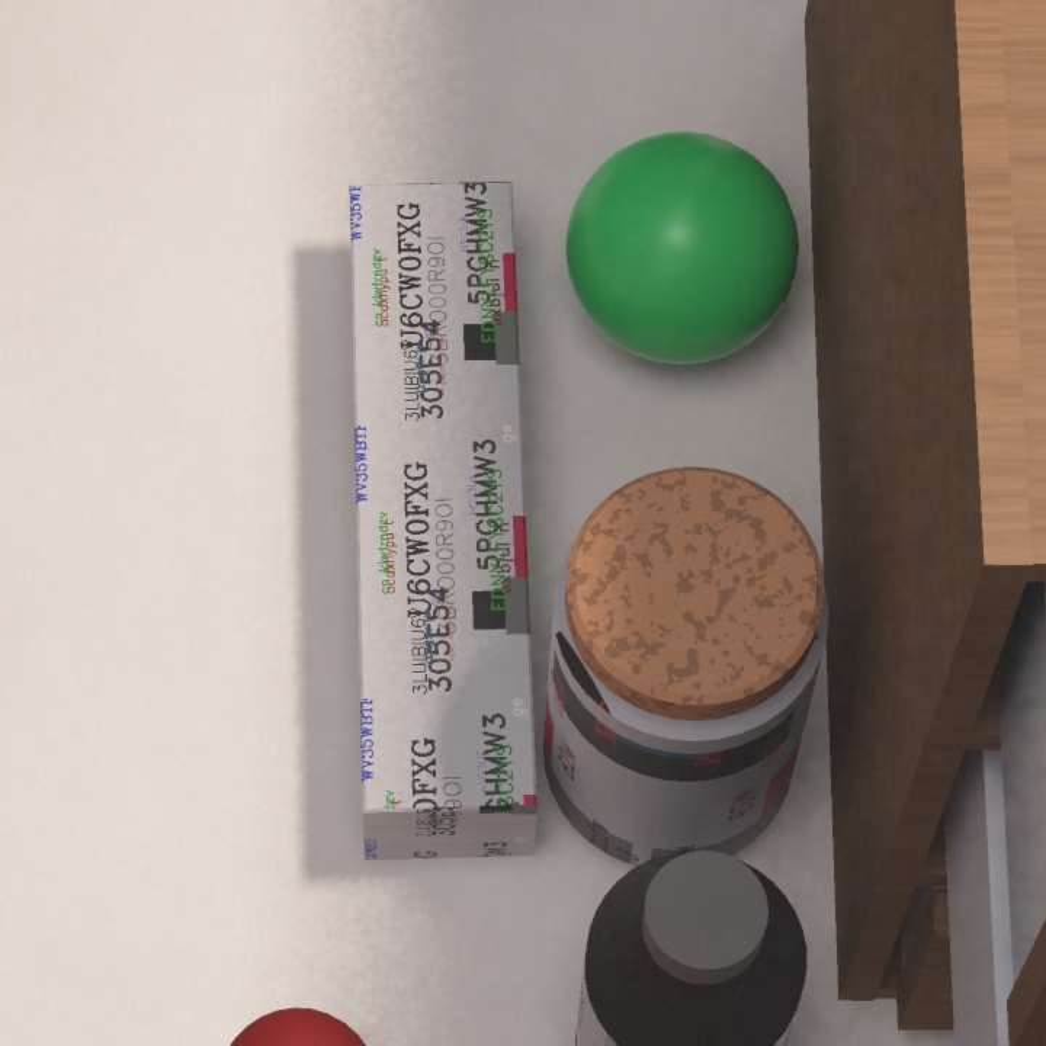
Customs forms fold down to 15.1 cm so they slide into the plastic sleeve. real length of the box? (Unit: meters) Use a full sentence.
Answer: Along its longest axis, the box measures 0.194 meters.
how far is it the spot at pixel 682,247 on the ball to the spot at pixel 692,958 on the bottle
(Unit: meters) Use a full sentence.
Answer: Measured in 3D, the distance from the spot at pixel 682,247 on the ball to the spot at pixel 692,958 on the bottle is 0.233 meters.
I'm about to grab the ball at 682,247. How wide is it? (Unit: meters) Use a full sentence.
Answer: The width across the ball at 682,247 works out to 0.065 meters.
